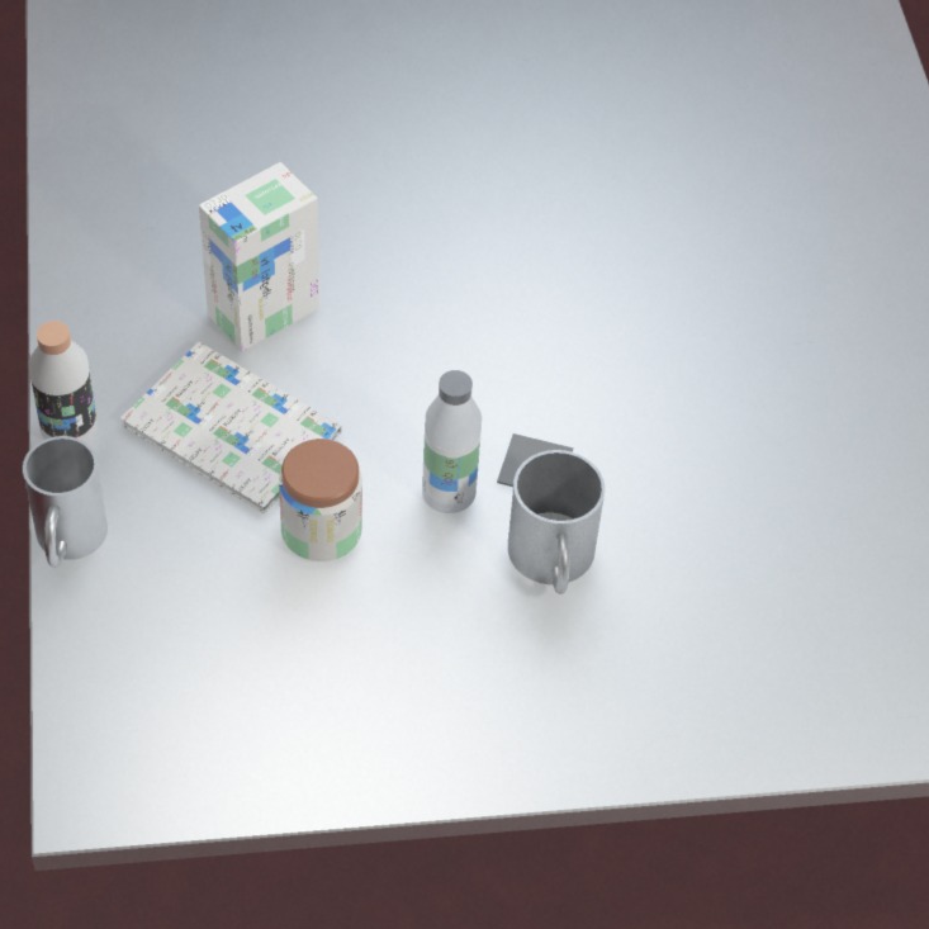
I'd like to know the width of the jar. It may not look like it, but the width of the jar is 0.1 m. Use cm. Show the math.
True size ≈ 10.0 cm, as given
Answer: 10.0 cm
